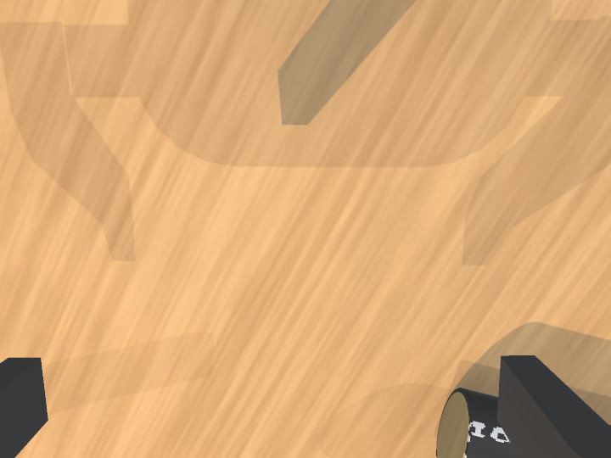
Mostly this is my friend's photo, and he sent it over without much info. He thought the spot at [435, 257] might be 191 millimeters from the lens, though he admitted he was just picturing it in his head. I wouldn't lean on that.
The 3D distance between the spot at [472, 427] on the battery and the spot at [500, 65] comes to 93 millimeters.
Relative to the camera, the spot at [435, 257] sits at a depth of 152 millimeters.
